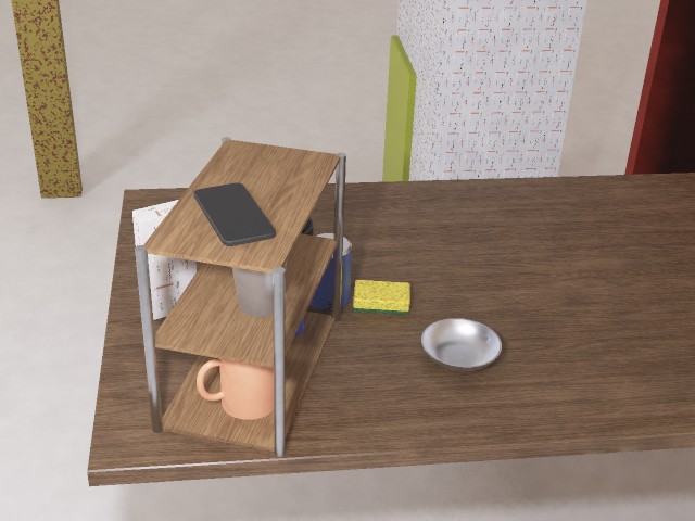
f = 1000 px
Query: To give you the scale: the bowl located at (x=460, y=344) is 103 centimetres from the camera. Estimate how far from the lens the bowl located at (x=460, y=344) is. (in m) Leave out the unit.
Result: 1.03
